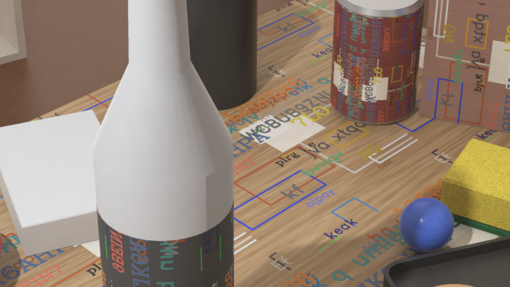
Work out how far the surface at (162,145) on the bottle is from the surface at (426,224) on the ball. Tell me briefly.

That's roughly 289 mm.

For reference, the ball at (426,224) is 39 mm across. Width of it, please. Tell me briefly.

I'll go with the given 39 mm.

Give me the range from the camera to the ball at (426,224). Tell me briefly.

The depth is 846 mm.

